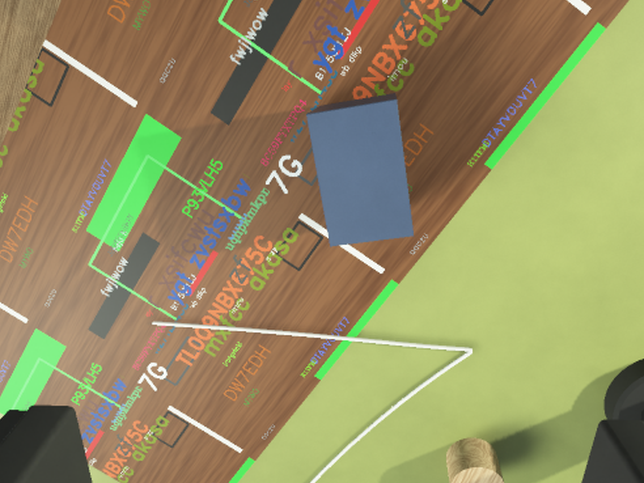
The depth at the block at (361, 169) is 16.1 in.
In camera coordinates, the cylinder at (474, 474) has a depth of 21.5 in.
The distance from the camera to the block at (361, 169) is 16.1 in.
